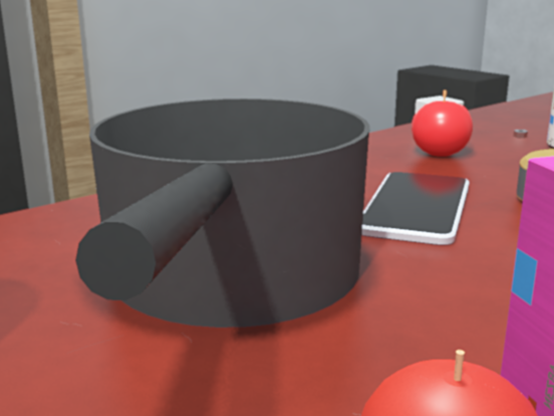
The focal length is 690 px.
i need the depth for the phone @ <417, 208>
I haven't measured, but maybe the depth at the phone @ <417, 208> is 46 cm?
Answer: The distance from the camera to the phone @ <417, 208> is 53.6 cm.
